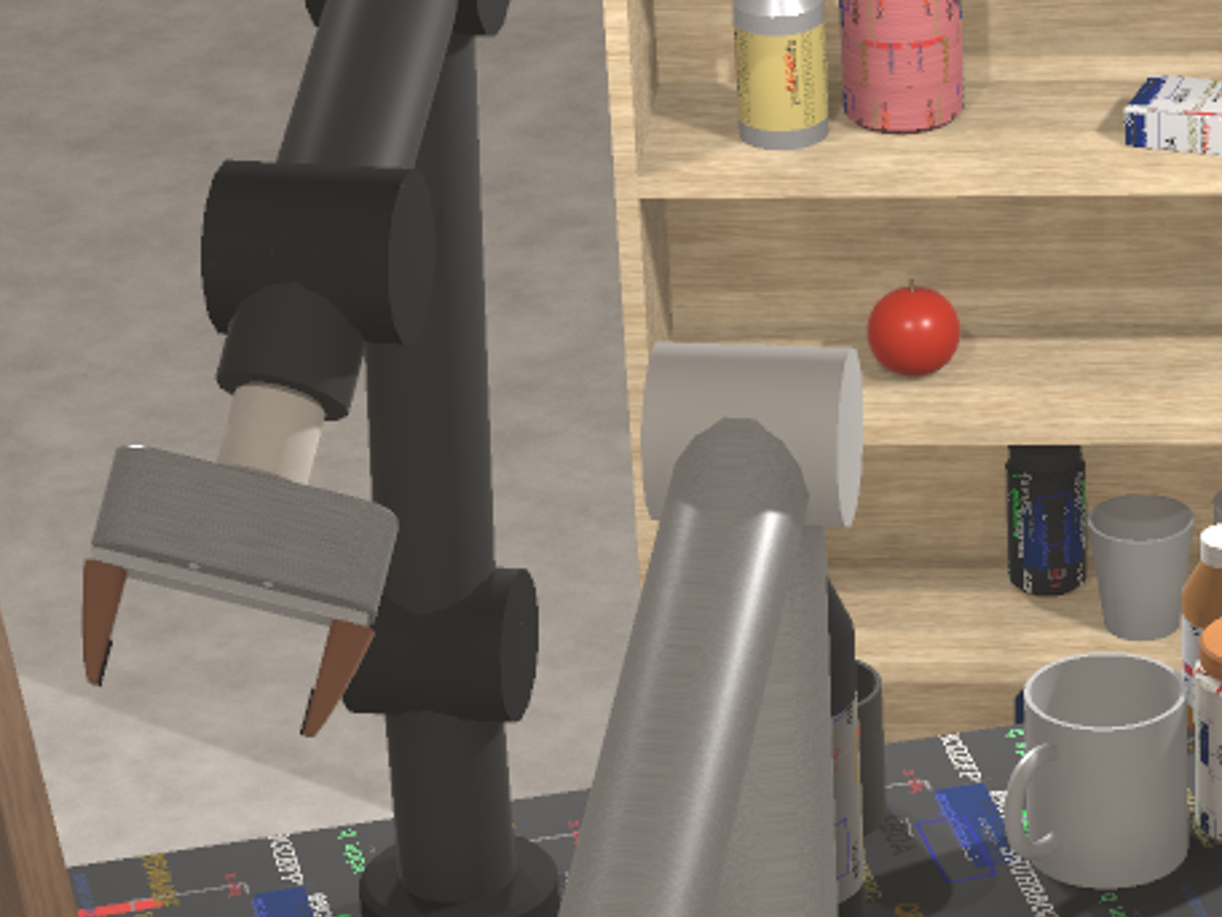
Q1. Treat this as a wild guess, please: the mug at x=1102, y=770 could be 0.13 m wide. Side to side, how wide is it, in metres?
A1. 0.09

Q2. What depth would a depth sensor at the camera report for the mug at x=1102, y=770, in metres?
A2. 3.02

